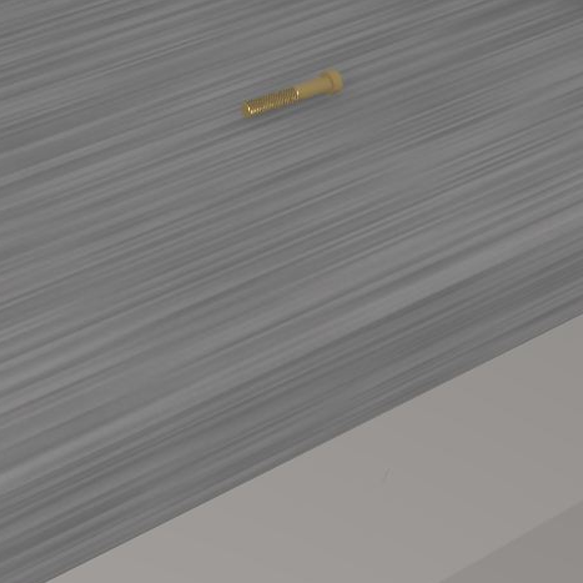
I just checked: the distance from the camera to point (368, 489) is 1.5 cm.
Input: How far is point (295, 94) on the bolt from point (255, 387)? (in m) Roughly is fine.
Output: 0.07 m
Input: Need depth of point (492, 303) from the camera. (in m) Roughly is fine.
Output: 0.33 m
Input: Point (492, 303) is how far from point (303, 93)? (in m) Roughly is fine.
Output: 0.05 m
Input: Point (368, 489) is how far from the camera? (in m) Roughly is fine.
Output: About 1.5 m, going by the photo. Is 1.5 cm a typo?
